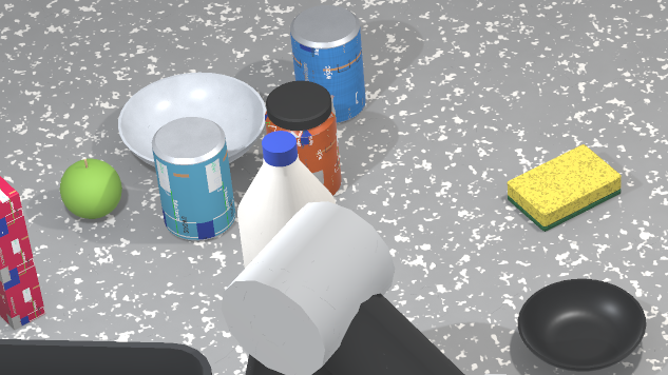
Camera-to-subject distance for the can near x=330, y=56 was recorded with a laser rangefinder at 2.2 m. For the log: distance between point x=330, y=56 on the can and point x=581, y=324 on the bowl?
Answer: 0.38 m
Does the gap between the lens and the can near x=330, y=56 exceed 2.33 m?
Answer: no
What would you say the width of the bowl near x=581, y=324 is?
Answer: 0.11 m
